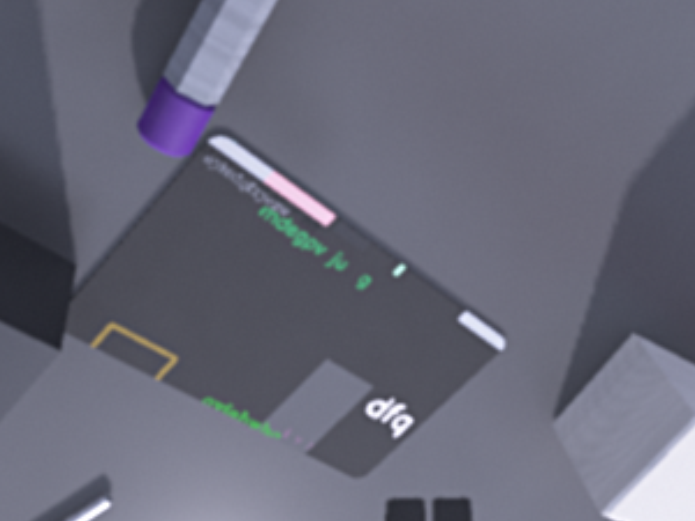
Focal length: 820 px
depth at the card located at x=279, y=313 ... 17.9 cm.
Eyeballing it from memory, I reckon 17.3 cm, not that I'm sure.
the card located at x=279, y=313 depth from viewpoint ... 17.9 cm.
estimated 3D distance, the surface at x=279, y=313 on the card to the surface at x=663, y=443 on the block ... 9.1 cm.
